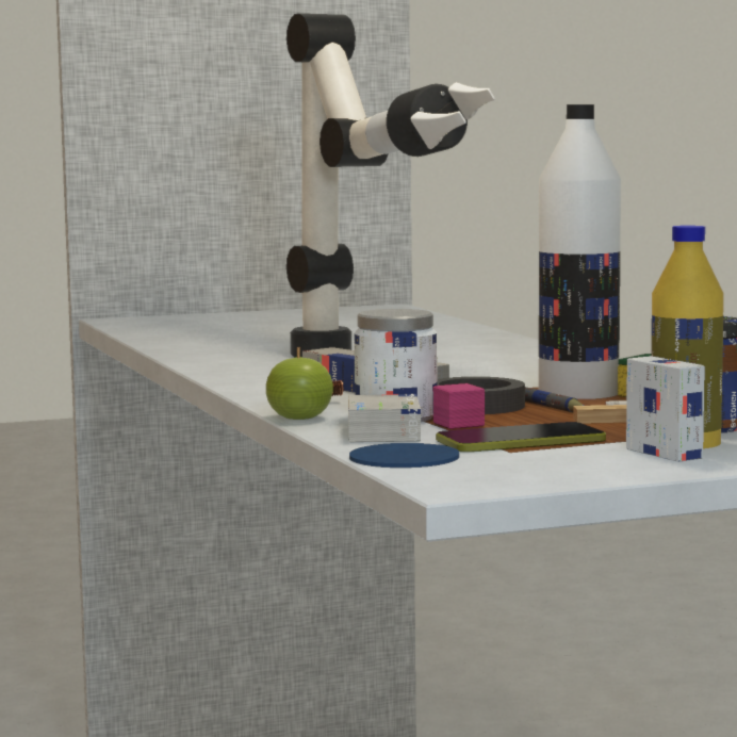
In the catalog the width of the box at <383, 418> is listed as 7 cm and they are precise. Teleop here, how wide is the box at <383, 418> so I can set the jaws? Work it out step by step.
Physical size ≈ 7.0 cm, as given
No estimate is needed, so the answer is 7.0 cm.
